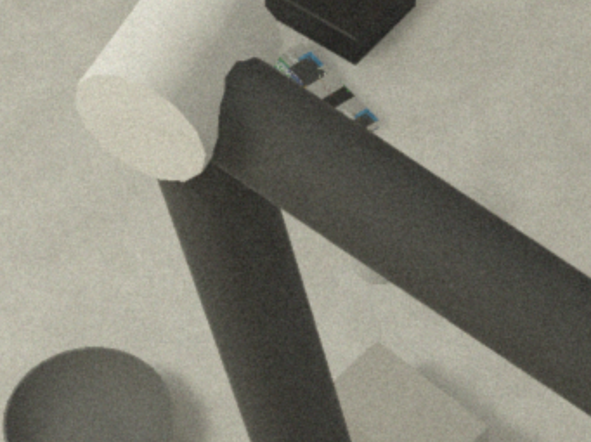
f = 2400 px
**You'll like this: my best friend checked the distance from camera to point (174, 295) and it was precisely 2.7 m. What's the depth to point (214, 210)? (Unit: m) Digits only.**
1.79

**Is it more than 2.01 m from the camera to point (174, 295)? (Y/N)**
Y.

